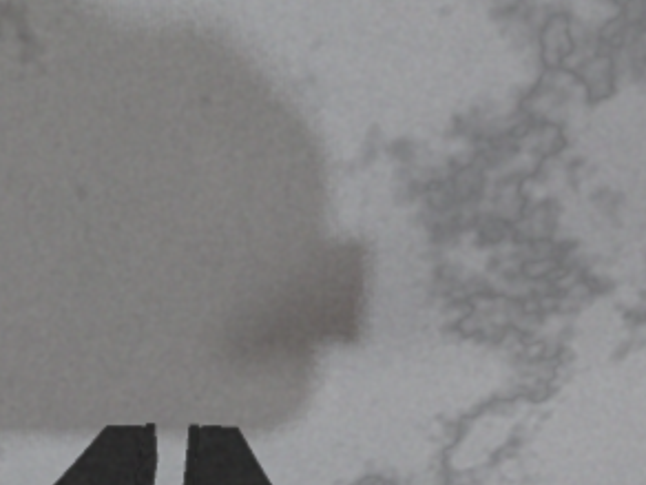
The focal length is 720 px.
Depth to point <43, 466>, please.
Approximately 12.2 centimeters.
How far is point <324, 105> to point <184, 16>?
That's roughly 2.2 centimeters.
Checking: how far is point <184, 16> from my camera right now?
It's roughly 9.6 centimeters from the lens.
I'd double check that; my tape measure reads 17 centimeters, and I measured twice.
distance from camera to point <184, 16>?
Based on your figure, 17 centimeters.
